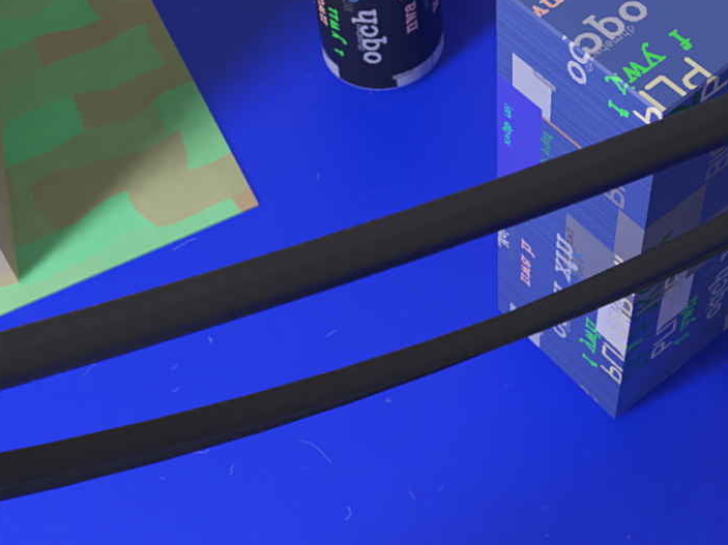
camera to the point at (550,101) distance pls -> Approximately 38.4 cm
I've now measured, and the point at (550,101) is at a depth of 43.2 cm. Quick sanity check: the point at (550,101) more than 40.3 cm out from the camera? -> Yep
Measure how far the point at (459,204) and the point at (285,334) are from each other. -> Approximately 30.9 cm
